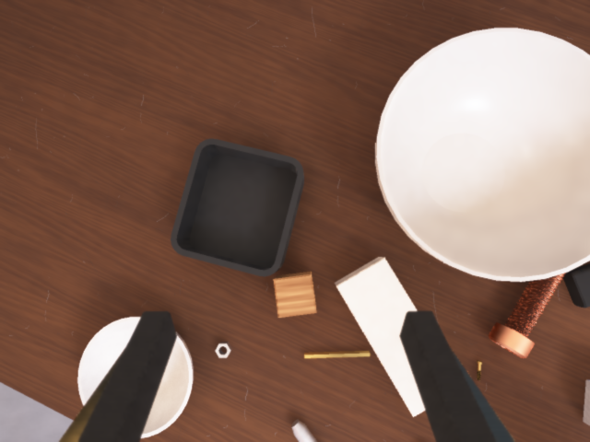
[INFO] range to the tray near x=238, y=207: 31.3 cm
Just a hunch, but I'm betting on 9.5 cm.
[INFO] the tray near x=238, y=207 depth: 31.3 cm
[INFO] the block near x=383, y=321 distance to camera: 27.5 cm
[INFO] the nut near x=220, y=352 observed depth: 30.3 cm
